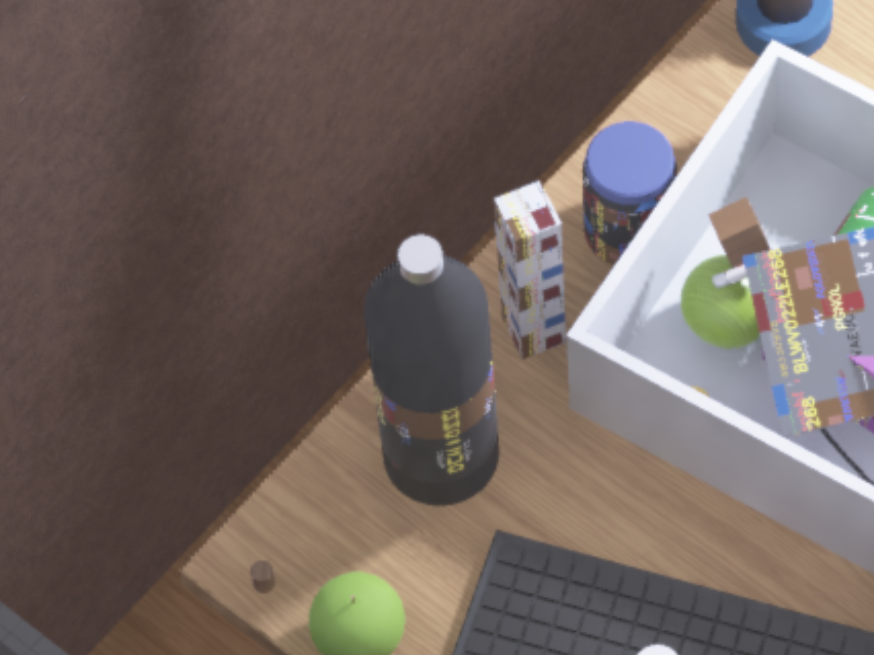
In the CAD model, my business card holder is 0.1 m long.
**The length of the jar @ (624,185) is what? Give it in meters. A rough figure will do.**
0.1

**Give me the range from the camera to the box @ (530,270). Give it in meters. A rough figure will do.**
2.9

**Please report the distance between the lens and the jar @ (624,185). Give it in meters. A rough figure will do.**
3

